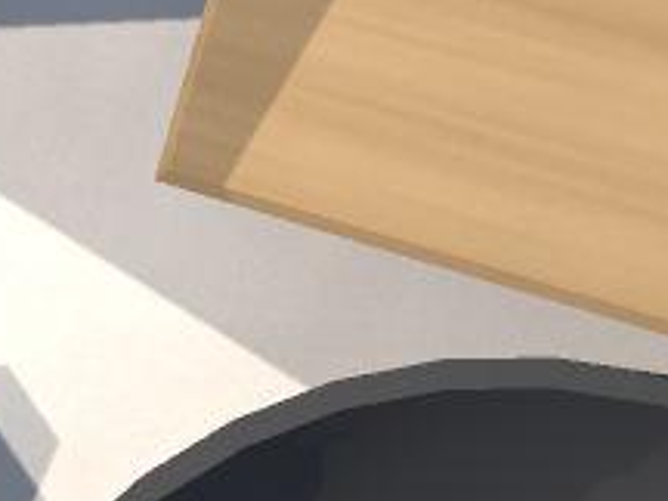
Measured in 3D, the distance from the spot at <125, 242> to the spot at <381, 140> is 0.05 m.
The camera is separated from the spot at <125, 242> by 0.2 m.
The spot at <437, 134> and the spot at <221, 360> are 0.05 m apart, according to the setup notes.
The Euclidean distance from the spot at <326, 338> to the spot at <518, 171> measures 0.05 m.
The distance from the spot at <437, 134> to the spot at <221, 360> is 0.05 m.
